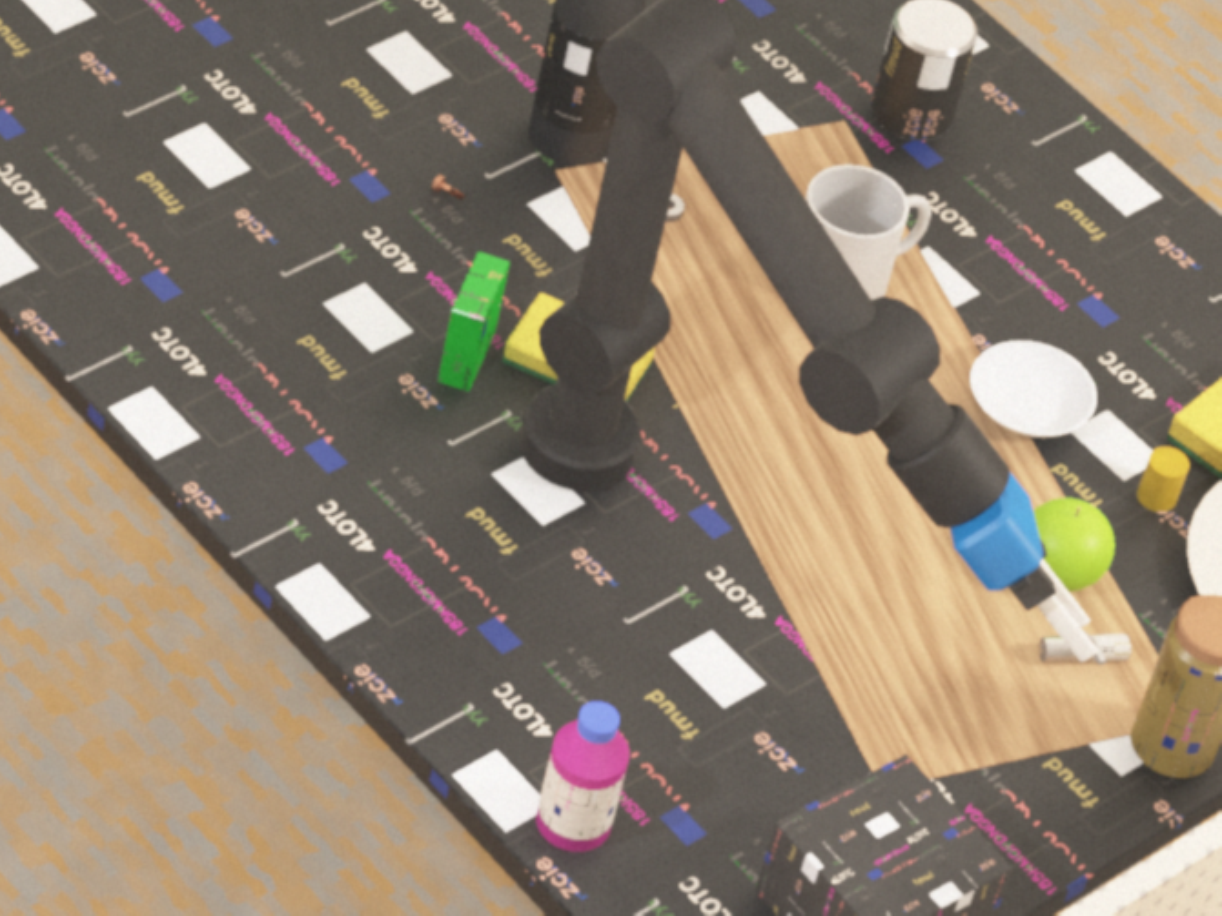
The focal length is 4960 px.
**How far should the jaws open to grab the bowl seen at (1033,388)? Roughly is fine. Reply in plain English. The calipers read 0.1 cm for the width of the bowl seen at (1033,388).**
That 0.1 cm doesn't fit this picture. I'd estimate 0.1 metres.

